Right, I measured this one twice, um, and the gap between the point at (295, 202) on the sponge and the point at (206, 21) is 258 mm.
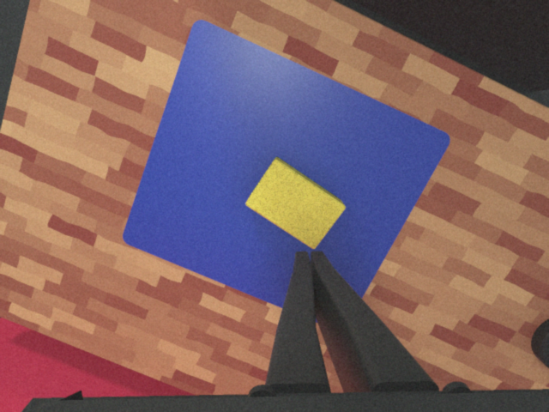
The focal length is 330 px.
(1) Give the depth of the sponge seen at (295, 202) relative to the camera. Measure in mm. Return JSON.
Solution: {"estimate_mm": 436}
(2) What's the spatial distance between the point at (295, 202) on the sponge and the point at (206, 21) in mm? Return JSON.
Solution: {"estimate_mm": 258}
